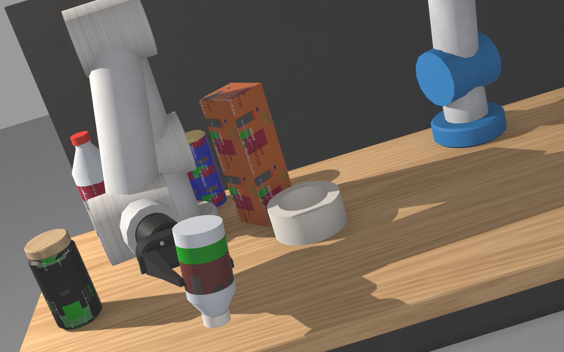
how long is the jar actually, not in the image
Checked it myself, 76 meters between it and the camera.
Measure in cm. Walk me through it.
76 meters can't be right, so I'll go by the picture.
Distance from the camera ≈ 100.2 cm
Edges: (42, 233), (84, 325)
Size in pixels = √((84 - 42)² + (325 - 233)²) = 101 px
Focal length ≈ 730 px
Real size = distance from the camera × size in pixels / focal length = 100.2 × 101 / 730 = 13.9 cm
